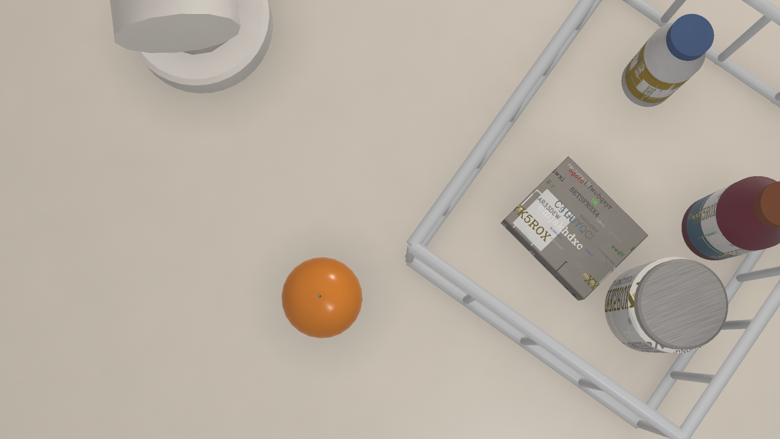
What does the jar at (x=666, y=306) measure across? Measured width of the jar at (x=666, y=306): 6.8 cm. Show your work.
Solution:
True size ≈ 6.8 cm (given)
Answer: 6.8 cm
